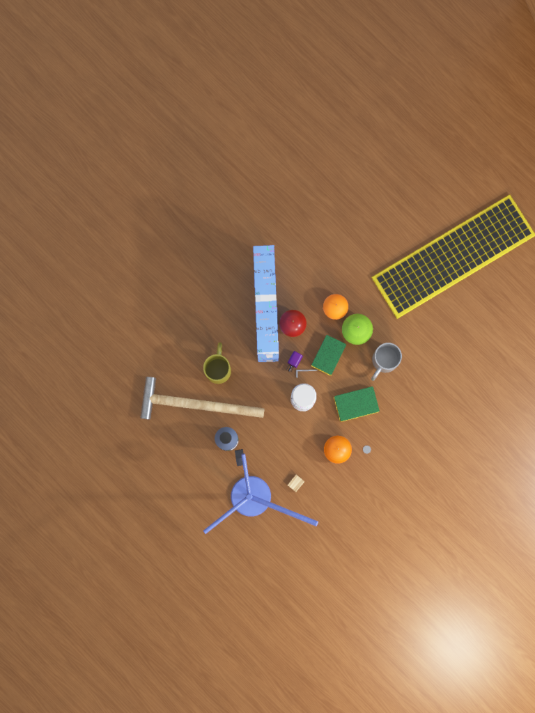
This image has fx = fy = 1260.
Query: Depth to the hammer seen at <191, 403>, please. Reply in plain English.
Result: 3.31 m, roughly.
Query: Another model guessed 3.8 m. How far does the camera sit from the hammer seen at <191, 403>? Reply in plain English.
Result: It's roughly 3.31 m from the lens.
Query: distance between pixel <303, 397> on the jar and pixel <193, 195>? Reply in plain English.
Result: 0.64 m or so.
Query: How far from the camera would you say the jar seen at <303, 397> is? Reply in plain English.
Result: It's roughly 3.2 m from the lens.
